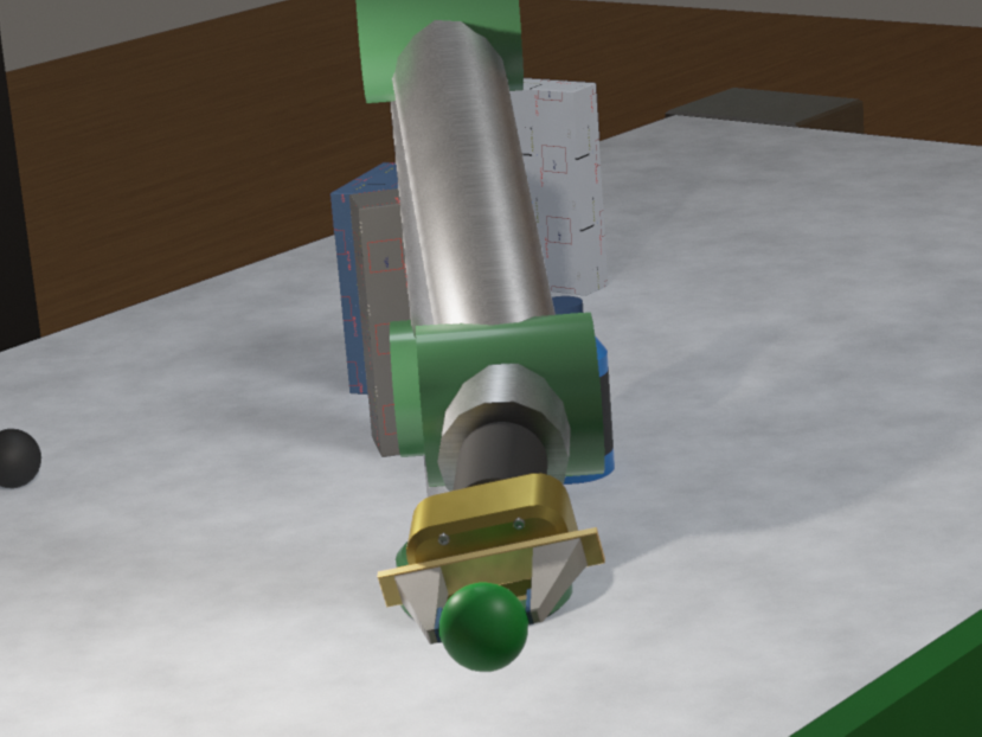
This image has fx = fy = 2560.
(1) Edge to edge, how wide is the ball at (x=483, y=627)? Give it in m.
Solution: 0.036 m
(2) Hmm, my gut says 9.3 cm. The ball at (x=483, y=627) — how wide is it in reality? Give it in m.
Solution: 0.036 m
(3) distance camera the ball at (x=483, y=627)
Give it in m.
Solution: 1.053 m
